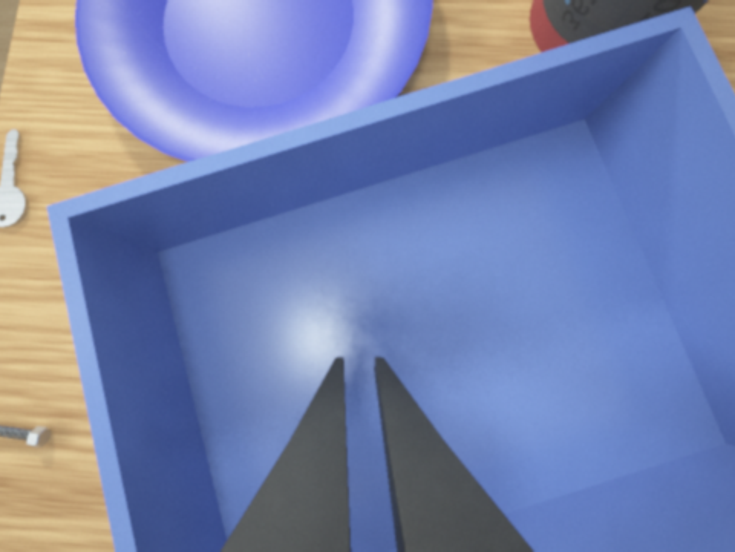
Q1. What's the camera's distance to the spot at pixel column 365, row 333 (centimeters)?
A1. 18 cm

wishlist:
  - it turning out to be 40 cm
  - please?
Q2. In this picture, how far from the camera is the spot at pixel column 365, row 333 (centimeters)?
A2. 18 cm

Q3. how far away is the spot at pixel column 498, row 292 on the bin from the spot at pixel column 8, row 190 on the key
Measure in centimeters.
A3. 25 cm

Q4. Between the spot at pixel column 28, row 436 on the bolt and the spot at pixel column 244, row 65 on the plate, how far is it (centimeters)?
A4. 20.6 cm

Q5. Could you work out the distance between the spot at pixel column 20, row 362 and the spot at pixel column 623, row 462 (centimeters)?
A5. 28.3 cm

